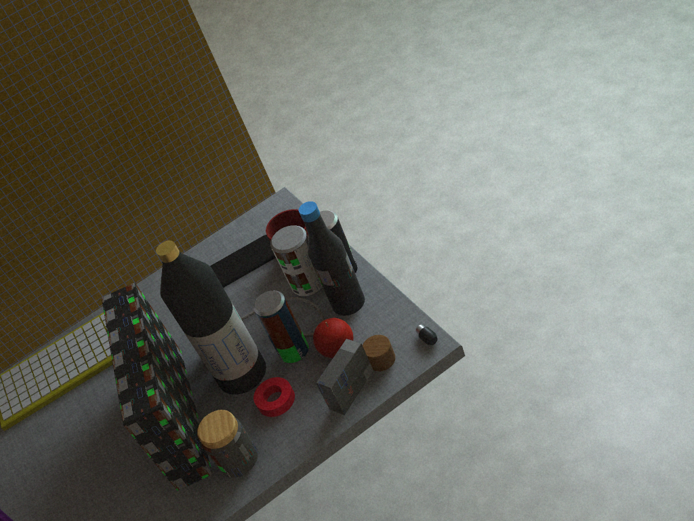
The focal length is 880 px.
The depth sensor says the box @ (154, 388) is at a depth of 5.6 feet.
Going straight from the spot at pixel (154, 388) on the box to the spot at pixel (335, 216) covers 1.9 feet.
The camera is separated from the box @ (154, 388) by 5.6 feet.
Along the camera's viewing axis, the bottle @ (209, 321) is 5.9 feet out.
